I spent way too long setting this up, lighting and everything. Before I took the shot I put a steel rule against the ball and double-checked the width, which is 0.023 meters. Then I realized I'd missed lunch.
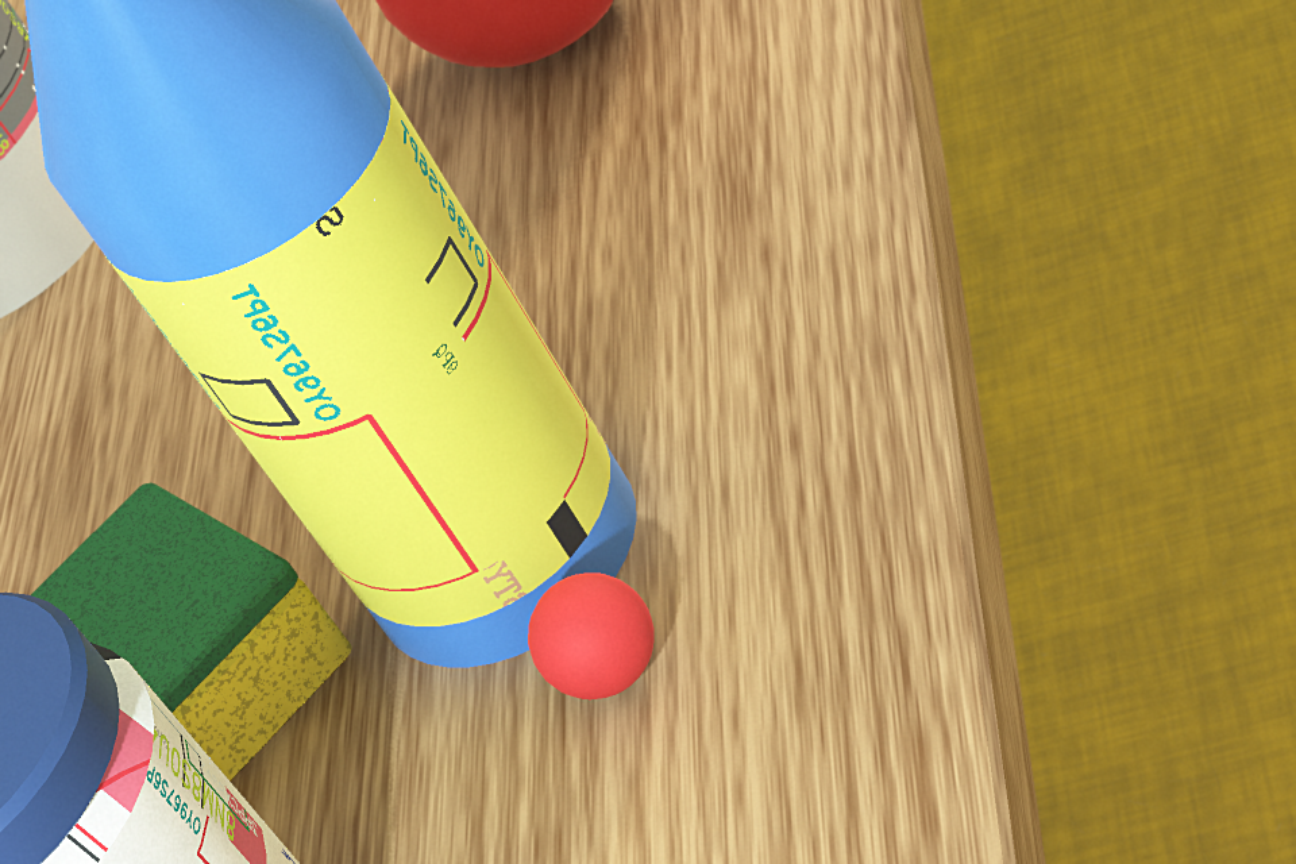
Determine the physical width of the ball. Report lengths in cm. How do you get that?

Actual size = 2.3 cm (as stated)
No estimate is needed, so the answer is 2.3 cm.
